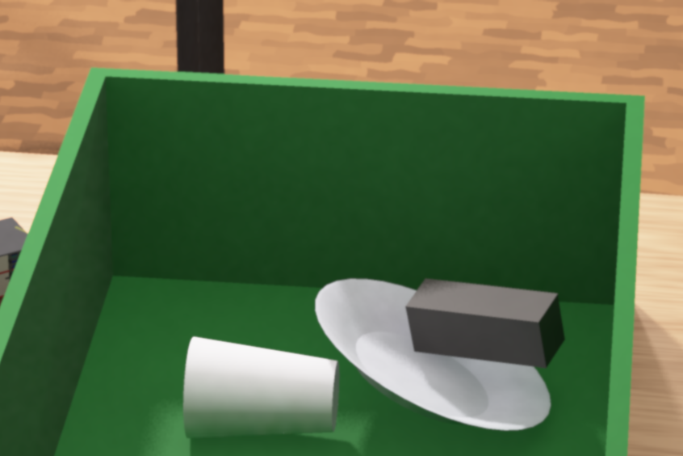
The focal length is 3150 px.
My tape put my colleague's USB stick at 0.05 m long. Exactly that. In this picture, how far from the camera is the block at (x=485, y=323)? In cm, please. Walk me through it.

Actual span: about 11.0 cm
Opposite edges: (407, 314), (563, 332)
Apparent span = sqrt((563 - 407)^2 + (332 - 314)^2) = 157 px
Distance from the camera = focal length * actual span / apparent span = 3150 * 11.0 / 157 = 220.7 cm
